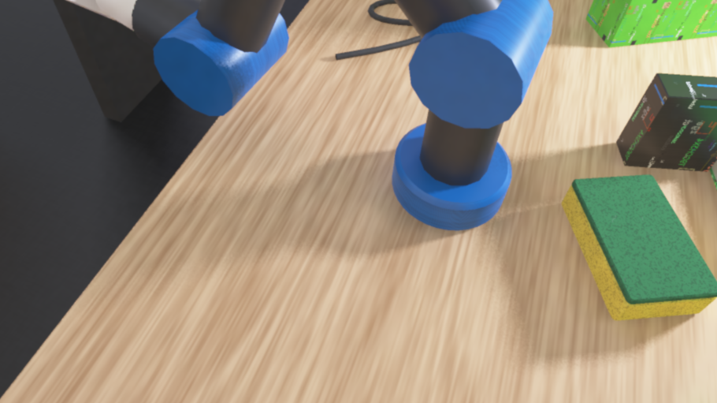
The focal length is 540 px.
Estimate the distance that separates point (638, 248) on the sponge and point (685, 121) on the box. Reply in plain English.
roughly 4.7 in
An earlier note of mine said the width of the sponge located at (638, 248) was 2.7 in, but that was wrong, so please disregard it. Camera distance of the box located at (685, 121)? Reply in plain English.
It's roughly 16.6 in from the lens.
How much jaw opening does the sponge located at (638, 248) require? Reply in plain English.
roughly 2.8 in
